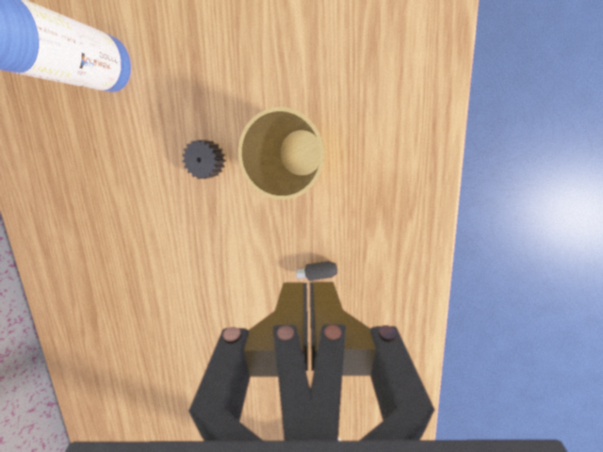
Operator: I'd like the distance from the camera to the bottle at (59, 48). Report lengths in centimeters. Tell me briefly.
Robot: Somewhere near 26.2 cm.
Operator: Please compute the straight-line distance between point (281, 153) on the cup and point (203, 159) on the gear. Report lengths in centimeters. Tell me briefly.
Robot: 8.5 cm
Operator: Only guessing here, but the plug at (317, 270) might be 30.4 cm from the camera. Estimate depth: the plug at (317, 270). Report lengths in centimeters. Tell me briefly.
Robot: Depth: 32.4 cm.
